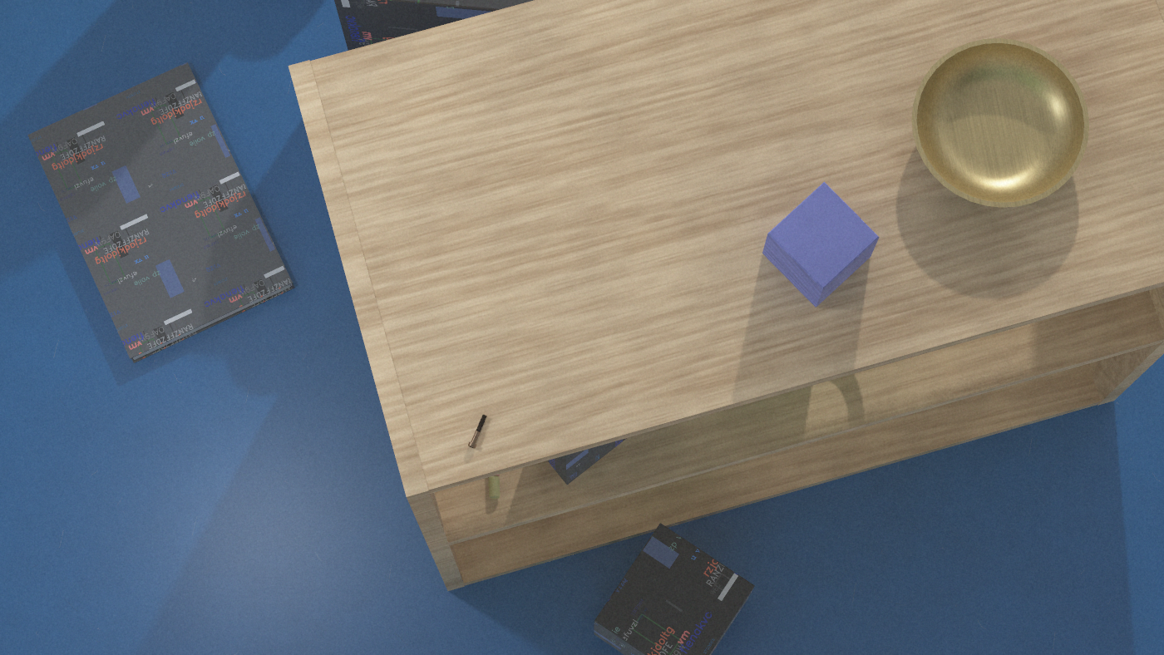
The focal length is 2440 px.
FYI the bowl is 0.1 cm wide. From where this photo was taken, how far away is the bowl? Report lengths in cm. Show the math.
0.1 cm can't be right, so I'll go by the picture.
Real size ≈ 10.2 cm
Opposite edges: (921, 83), (1079, 162)
Size in the image = sqrt((1079 - 921)^2 + (162 - 83)^2) = 177 px
Distance = focal length * real size / size in the image = 2440 * 10.2 / 177 = 140.6 cm
